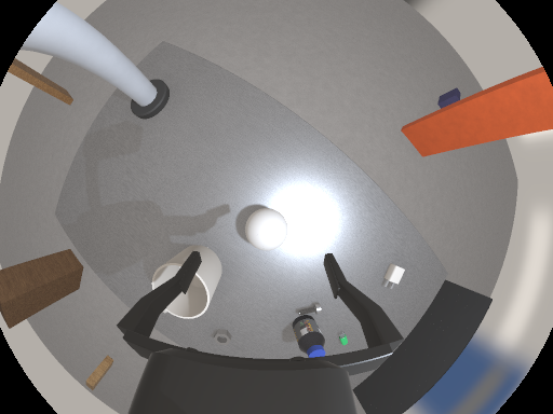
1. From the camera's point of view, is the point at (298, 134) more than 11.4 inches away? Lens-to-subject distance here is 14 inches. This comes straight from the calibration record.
Yes
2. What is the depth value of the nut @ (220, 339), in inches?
13.6 inches
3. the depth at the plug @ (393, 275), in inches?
14.4 inches
